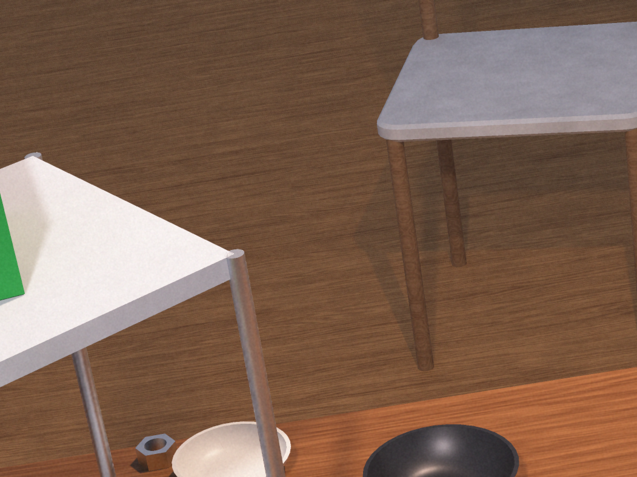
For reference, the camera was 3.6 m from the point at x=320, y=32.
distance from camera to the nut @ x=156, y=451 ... 1 m
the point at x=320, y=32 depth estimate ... 3.6 m
